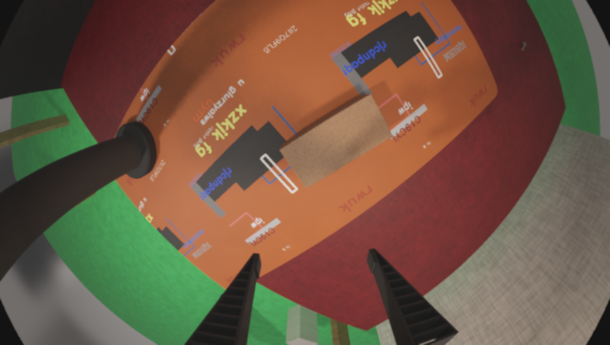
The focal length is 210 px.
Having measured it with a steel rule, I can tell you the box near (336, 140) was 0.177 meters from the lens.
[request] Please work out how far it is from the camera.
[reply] 0.177 meters
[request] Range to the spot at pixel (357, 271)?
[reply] 0.268 meters
